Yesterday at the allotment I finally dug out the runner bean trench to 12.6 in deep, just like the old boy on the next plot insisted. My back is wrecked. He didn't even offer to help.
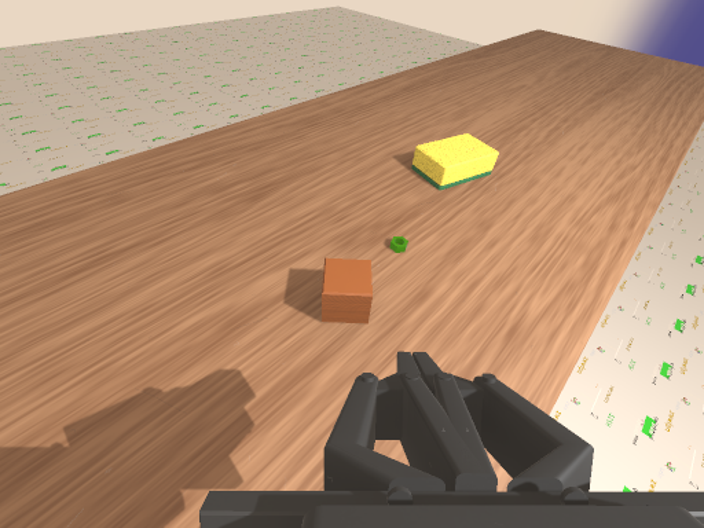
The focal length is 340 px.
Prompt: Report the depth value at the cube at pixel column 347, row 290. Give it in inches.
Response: Around 10.3 in

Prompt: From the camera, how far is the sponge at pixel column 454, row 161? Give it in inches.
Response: Around 16.7 in

